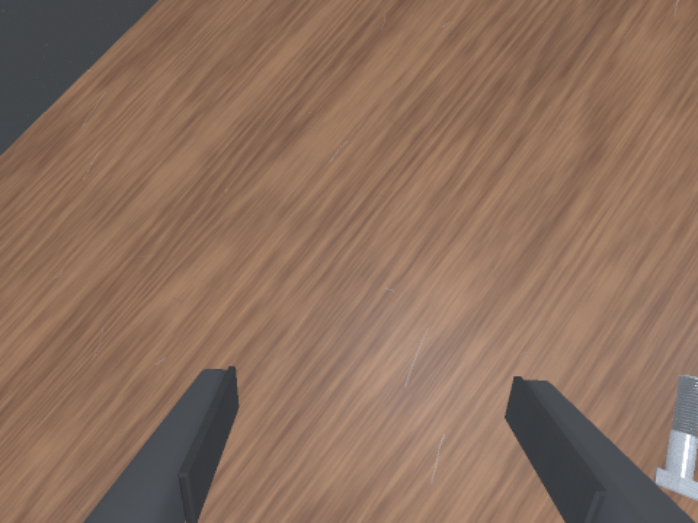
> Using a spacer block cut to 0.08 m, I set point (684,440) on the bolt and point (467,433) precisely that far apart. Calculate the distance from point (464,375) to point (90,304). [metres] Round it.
0.2 m.
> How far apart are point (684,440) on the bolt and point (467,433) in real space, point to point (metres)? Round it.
0.08 m.
